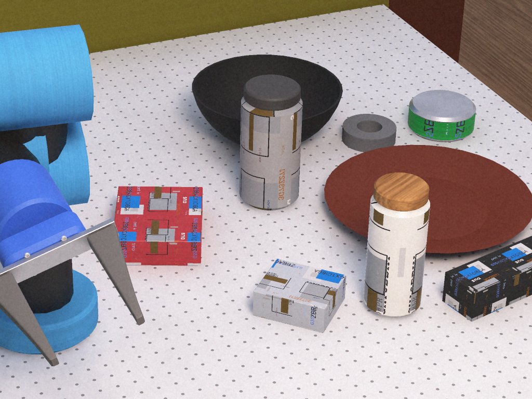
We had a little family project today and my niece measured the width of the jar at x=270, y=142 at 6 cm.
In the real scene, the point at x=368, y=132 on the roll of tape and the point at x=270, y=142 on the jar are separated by 22 cm, point to point.
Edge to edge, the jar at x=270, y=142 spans 6 cm.
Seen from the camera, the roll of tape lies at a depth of 166 cm.
